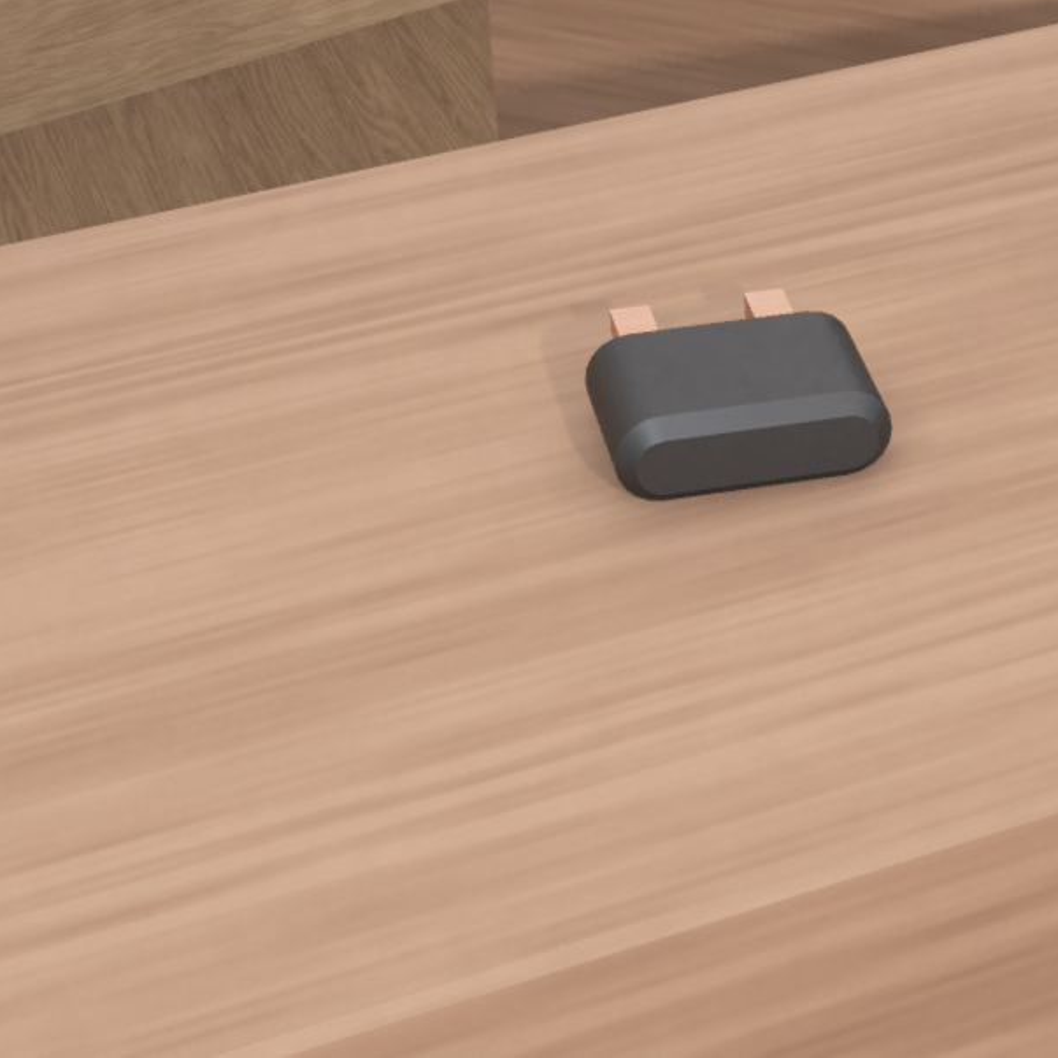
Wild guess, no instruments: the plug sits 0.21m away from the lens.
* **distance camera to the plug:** 0.522m
